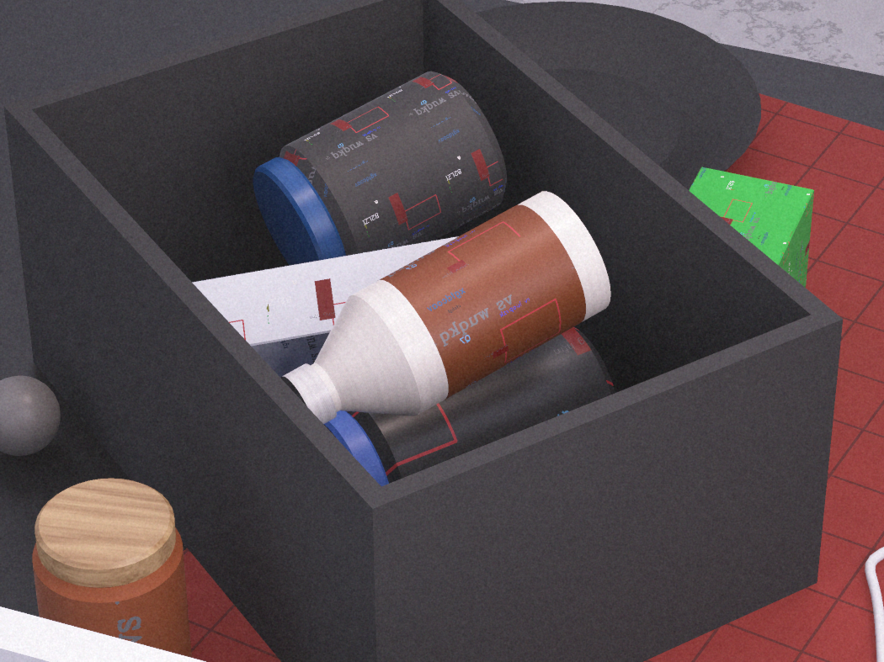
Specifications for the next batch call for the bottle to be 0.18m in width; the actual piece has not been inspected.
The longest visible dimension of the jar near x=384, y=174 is 0.13m.
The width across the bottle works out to 0.07m.
